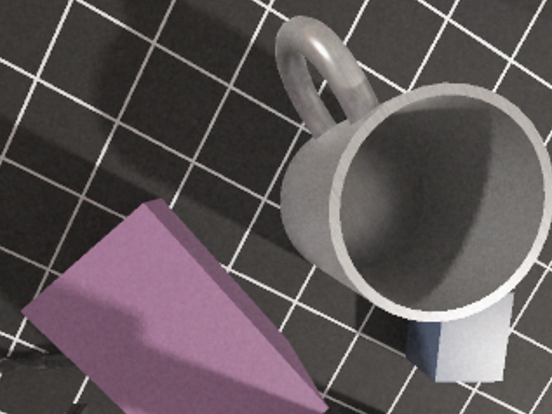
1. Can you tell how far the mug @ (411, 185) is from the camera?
About 8.2 in
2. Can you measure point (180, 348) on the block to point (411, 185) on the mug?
About 5 in
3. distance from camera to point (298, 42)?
About 5.7 in
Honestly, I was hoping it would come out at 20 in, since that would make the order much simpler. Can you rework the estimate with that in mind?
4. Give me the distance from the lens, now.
About 5.7 in
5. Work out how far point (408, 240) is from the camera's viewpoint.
About 8.3 in
